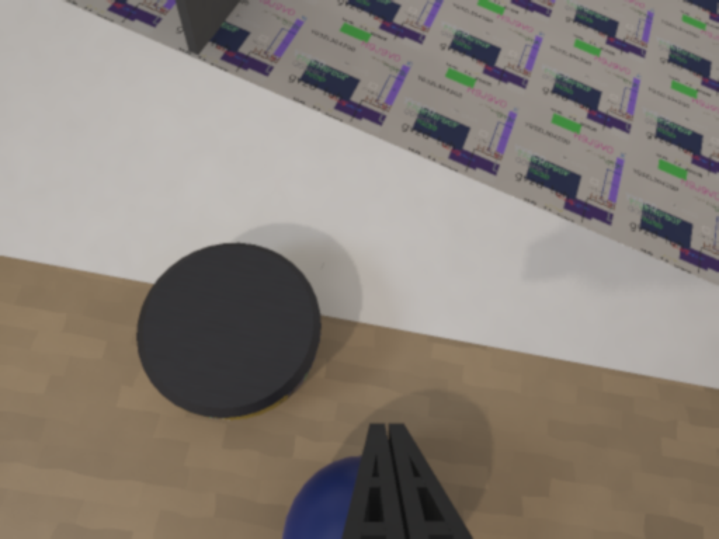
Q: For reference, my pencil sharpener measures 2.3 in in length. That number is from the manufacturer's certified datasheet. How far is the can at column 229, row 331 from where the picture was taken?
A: 8 in
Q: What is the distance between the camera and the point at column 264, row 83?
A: 54.4 in
